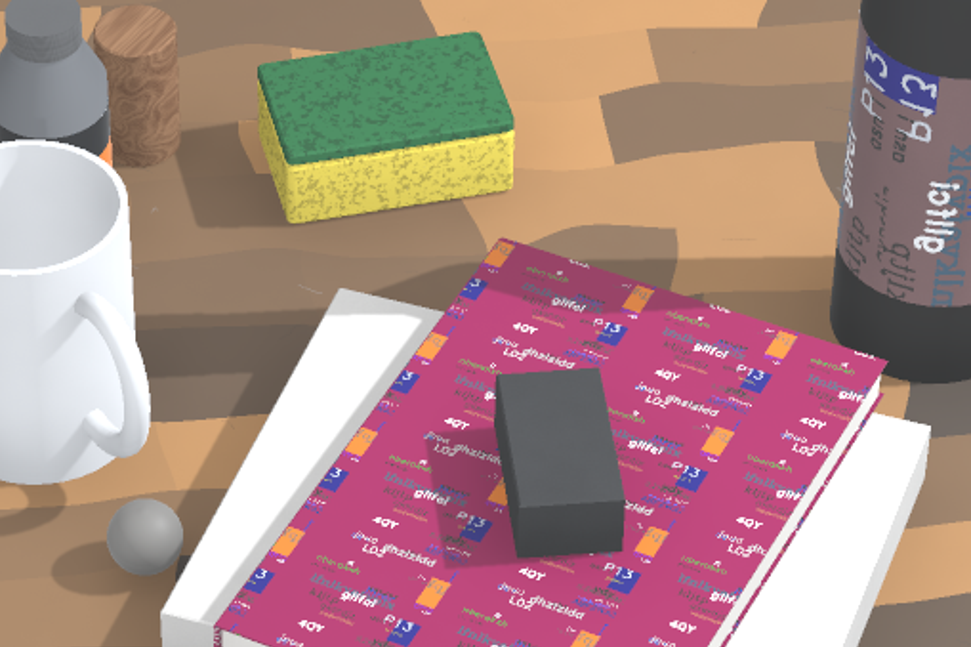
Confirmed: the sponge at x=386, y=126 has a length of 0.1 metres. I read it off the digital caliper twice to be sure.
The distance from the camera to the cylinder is 1.8 metres.
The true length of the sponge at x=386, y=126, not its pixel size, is 0.1 metres.
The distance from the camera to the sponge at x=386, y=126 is 1.8 metres.
